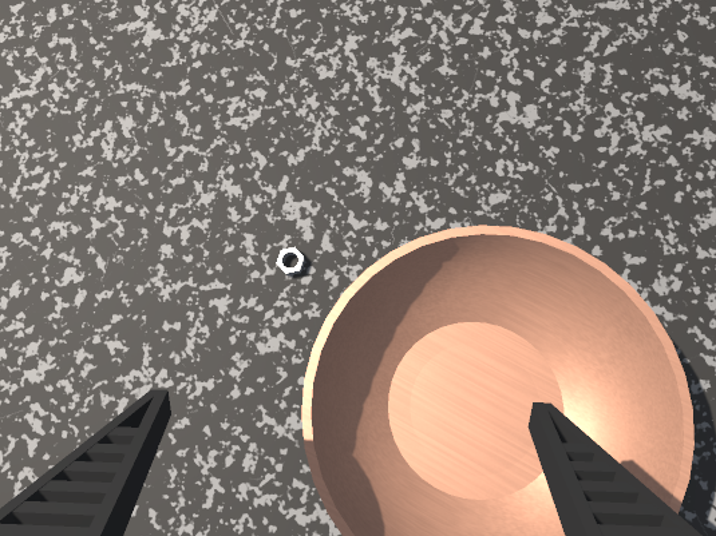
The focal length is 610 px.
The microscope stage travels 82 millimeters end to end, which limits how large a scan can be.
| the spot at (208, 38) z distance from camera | 261 millimeters |
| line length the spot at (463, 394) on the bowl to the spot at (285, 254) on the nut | 85 millimeters |
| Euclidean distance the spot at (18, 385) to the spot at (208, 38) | 163 millimeters |
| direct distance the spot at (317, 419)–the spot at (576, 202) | 132 millimeters |
